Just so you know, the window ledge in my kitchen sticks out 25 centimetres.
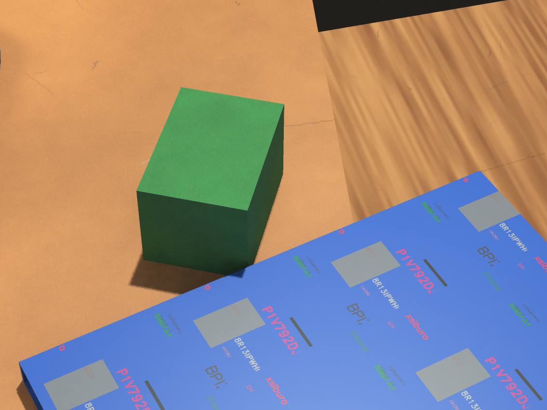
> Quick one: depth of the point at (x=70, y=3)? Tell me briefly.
The depth of the point at (x=70, y=3) is 60.7 centimetres.
